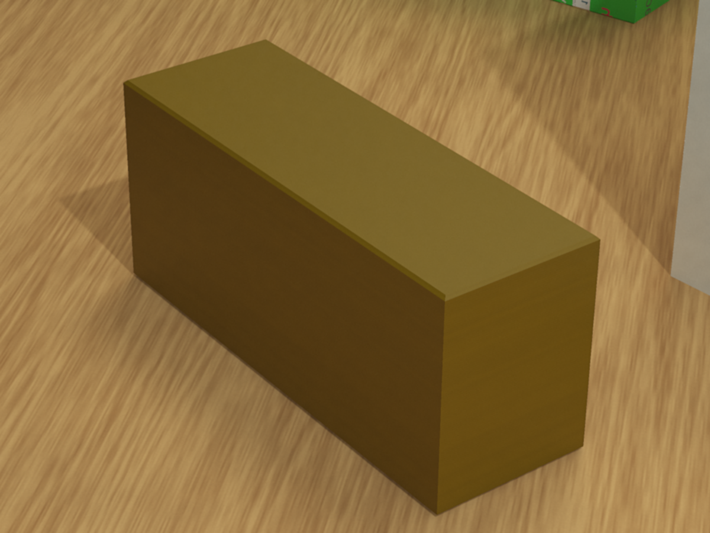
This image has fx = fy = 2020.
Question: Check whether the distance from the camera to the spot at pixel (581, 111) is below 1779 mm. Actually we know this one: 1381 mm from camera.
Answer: Yes

